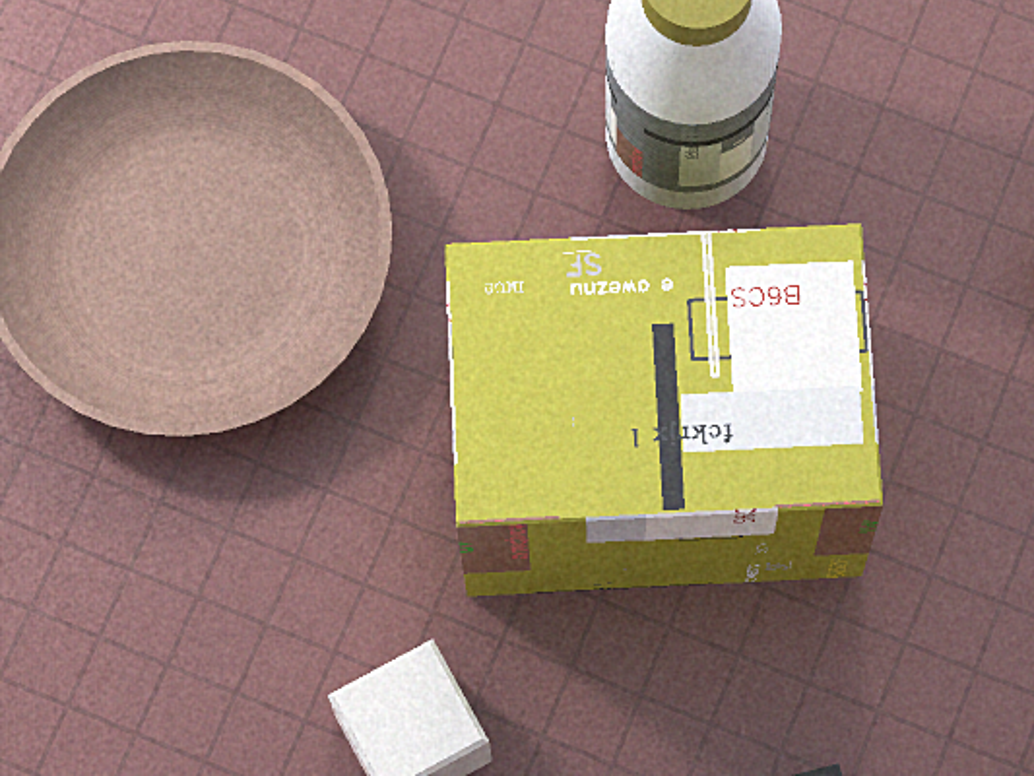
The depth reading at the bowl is 107.3 cm.
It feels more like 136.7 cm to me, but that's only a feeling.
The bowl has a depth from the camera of 107.3 cm.
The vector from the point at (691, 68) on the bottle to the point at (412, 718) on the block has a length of 19.2 cm.
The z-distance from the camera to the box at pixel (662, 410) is 97.6 cm.
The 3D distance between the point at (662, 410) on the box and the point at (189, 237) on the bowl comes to 17.4 cm.
